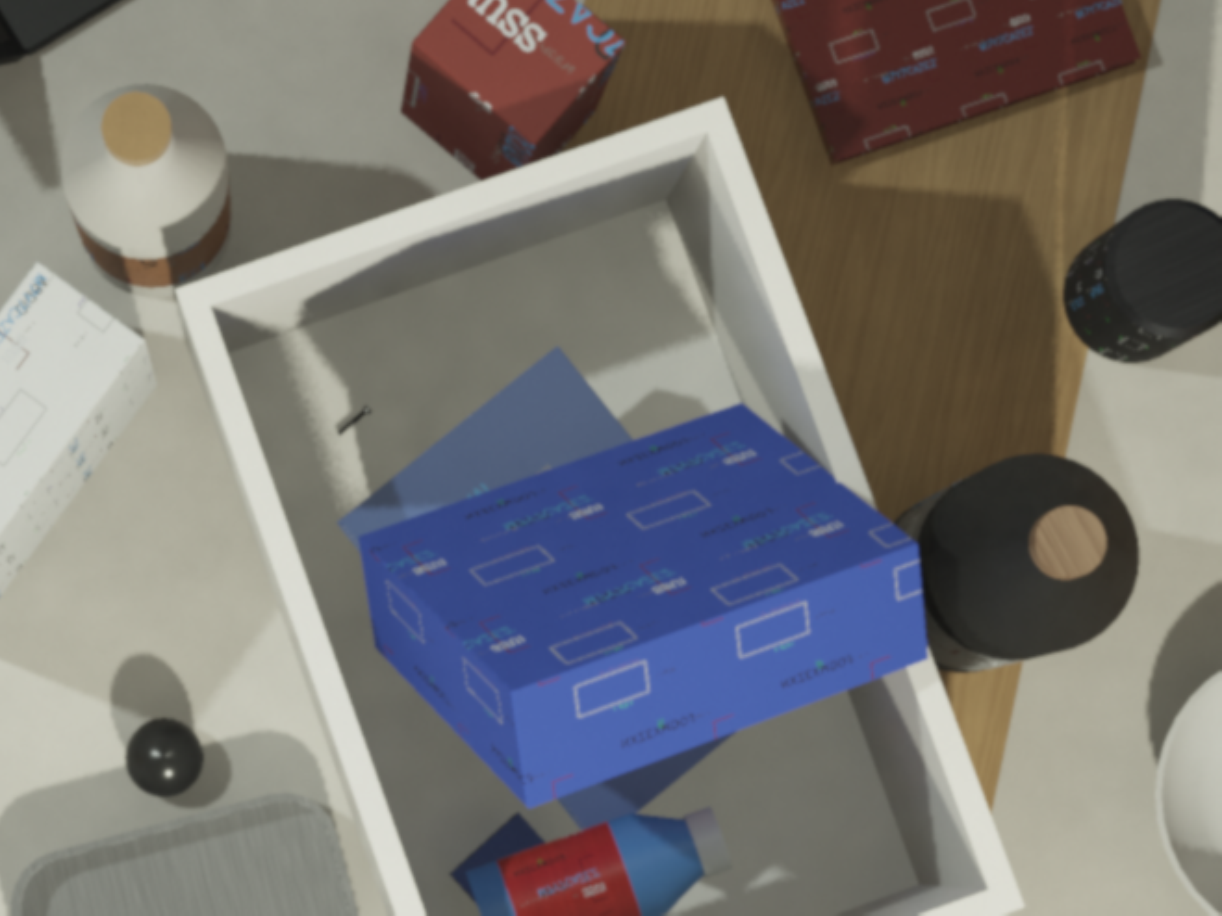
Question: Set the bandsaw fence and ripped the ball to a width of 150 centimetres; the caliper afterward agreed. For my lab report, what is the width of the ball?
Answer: 150 centimetres can't be right. It looks like about 4 centimetres.

